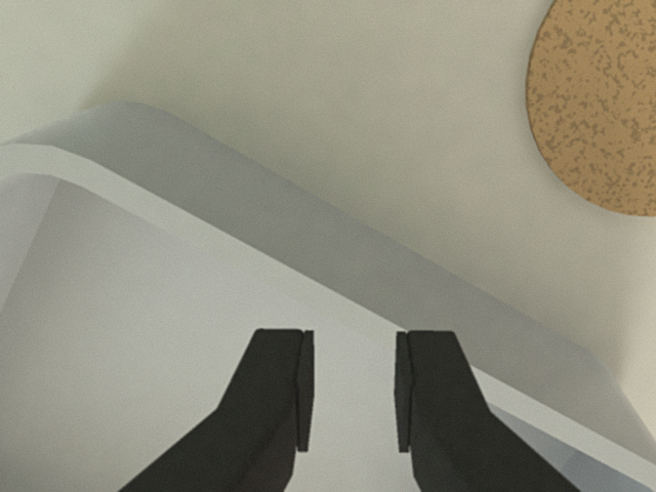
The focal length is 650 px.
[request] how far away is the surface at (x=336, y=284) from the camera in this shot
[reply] 0.167 m
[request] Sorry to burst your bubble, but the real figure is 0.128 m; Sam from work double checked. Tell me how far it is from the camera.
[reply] 0.128 m
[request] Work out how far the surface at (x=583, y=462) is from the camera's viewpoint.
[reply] 0.187 m
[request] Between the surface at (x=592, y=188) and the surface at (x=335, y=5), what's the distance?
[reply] 0.078 m
